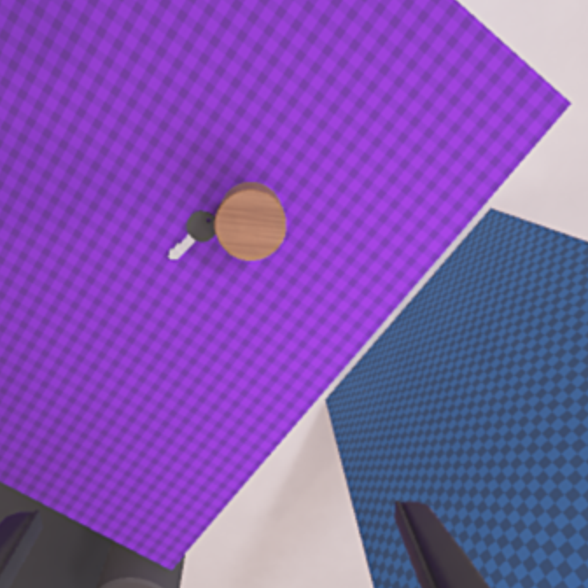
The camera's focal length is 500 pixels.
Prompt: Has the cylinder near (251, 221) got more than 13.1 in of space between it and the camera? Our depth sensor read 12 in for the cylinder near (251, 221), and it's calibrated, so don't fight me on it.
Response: No.

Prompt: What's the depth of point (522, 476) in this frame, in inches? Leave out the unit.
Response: 22.2

